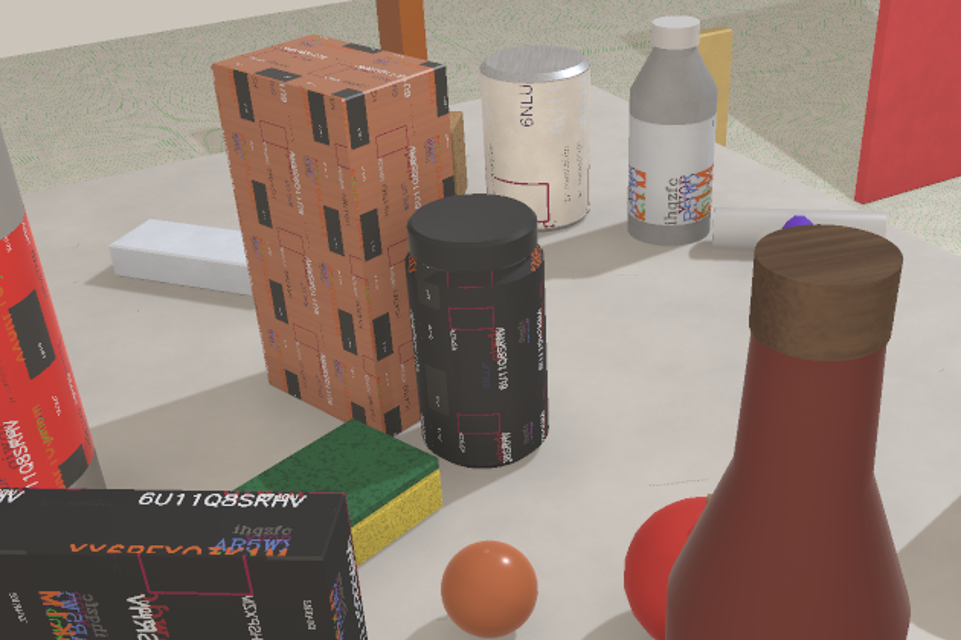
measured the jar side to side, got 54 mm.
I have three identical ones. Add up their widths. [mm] 162mm.
